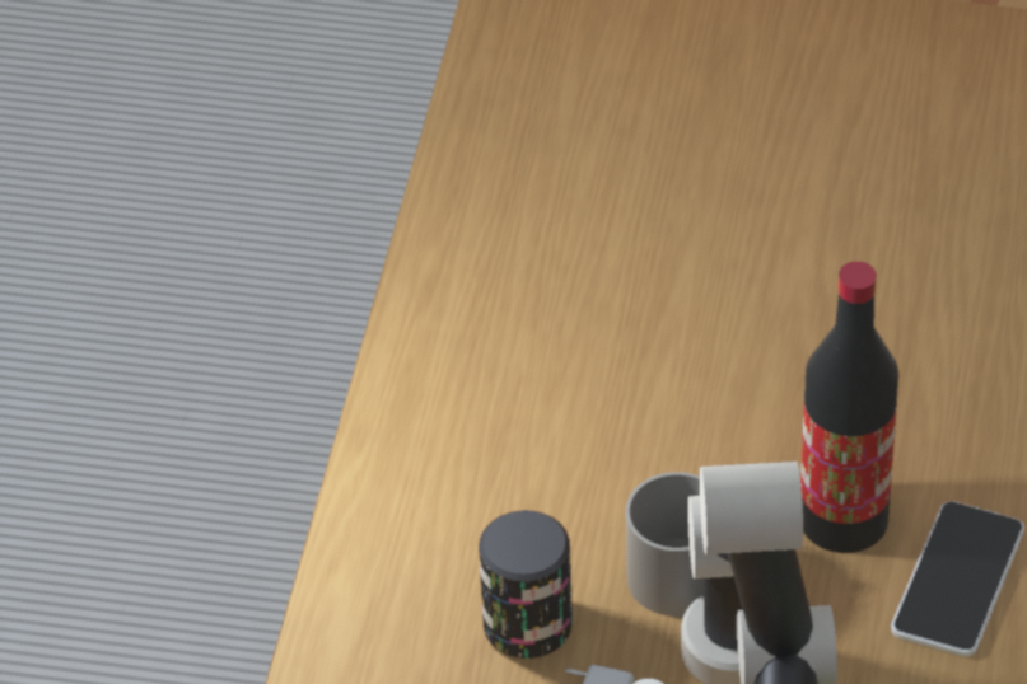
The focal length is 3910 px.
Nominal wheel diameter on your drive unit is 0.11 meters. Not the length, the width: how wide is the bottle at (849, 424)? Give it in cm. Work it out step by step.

Distance ≈ 316.9 cm
Endpoints: (805, 404), (896, 409)
Apparent size = √((896 - 805)² + (409 - 404)²) = 91 px
Actual size = distance · apparent size / focal length = 316.9 · 91 / 3910 = 7.4 cm
